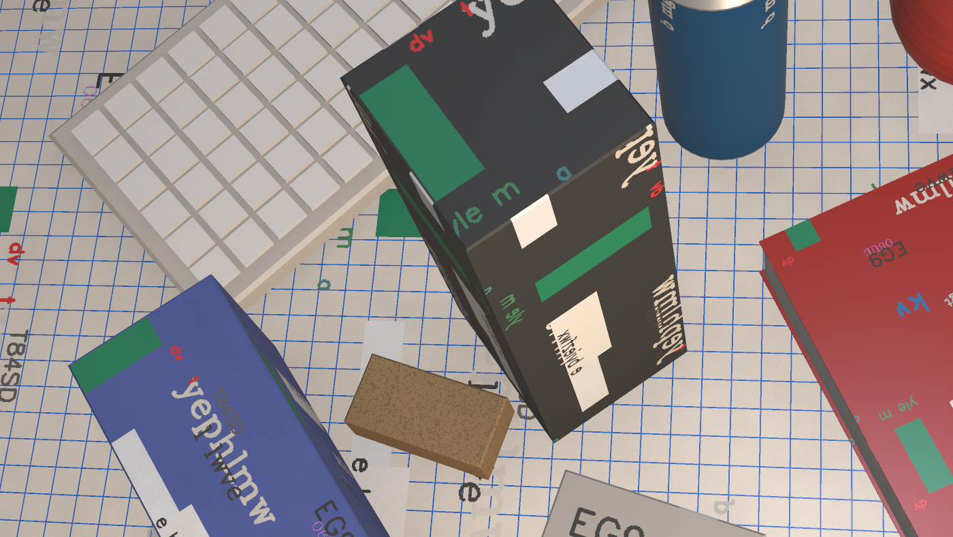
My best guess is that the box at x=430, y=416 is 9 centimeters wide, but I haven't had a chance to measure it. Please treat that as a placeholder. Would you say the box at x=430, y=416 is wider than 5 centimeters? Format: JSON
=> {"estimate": false}
